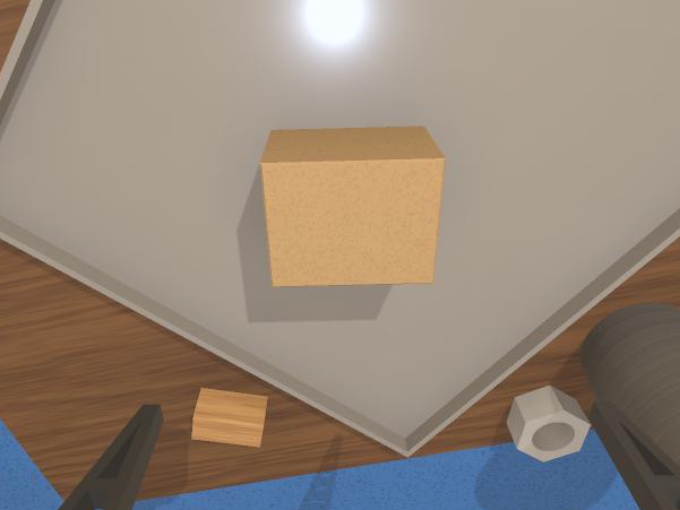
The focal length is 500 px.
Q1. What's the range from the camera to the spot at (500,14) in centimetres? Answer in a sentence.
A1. The camera sees the spot at (500,14) at a depth of 20.5 centimetres.

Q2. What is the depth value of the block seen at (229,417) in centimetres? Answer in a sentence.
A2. Relative to the camera, the block seen at (229,417) sits at a depth of 28.8 centimetres.

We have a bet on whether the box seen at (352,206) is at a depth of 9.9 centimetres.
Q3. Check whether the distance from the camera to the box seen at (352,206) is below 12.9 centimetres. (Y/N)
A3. N

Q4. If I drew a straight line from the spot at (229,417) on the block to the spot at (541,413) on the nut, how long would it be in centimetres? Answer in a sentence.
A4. Between the spot at (229,417) on the block and the spot at (541,413) on the nut, the distance is 18.1 centimetres.

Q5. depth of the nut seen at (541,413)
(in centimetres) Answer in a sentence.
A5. The camera depth at the nut seen at (541,413) is 29.6 centimetres.

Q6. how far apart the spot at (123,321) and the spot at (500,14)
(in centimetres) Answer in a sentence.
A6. The vector from the spot at (123,321) to the spot at (500,14) has a length of 24.1 centimetres.

